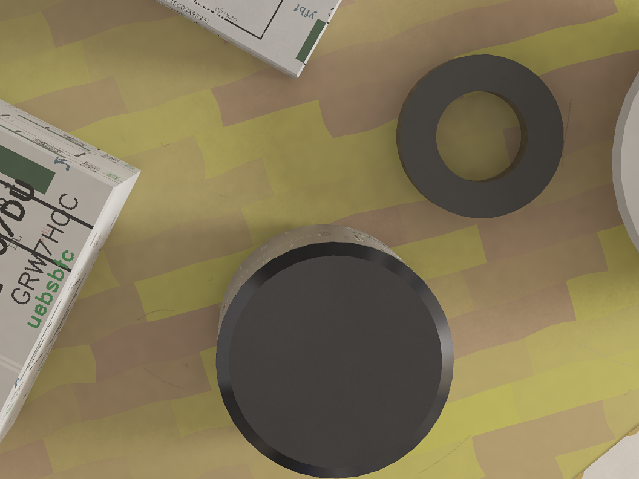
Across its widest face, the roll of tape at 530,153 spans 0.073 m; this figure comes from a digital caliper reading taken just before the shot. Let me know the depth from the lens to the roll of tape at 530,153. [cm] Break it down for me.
True size = 7.3 cm, as given
Edges: (396, 136), (563, 136)
Size in the image = 563 - 396 = 167 px
Focal length: about 2220 px
Depth = focal length * true size / size in the image = 2220 * 7.3 / 167 = 97.0 cm
